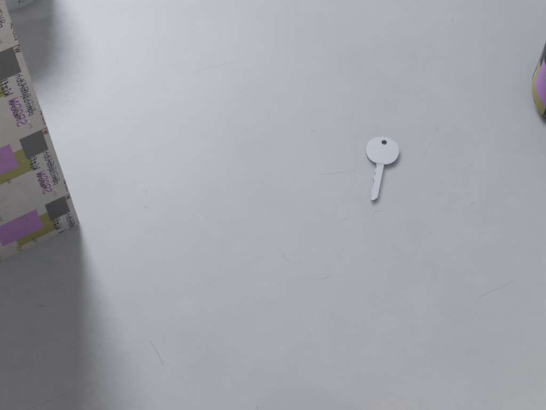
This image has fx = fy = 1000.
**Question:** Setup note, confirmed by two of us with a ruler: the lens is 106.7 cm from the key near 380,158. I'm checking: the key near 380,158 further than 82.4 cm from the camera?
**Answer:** Yes

